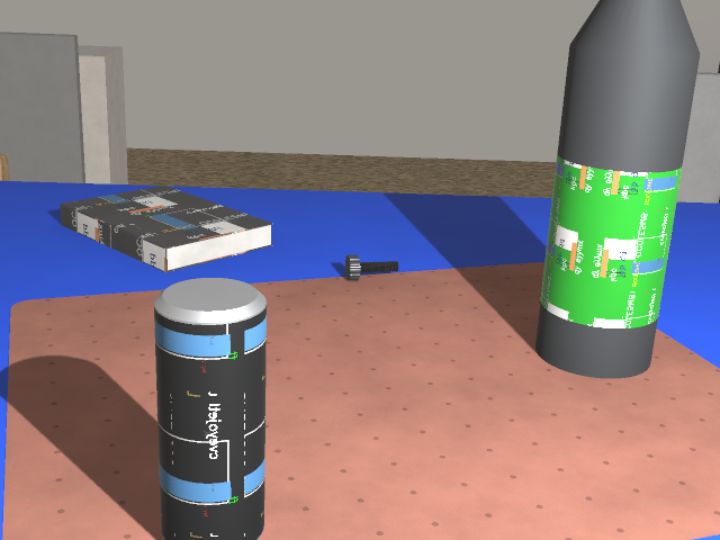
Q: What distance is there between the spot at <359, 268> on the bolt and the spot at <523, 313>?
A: The vector from the spot at <359, 268> on the bolt to the spot at <523, 313> has a length of 15.3 cm.
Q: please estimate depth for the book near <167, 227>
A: Measured from the camera, the book near <167, 227> is 91.5 cm away.
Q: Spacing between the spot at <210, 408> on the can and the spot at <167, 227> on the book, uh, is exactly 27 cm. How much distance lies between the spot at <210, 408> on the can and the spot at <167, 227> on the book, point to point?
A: Measured in 3D, the distance from the spot at <210, 408> on the can to the spot at <167, 227> on the book is 27 cm.
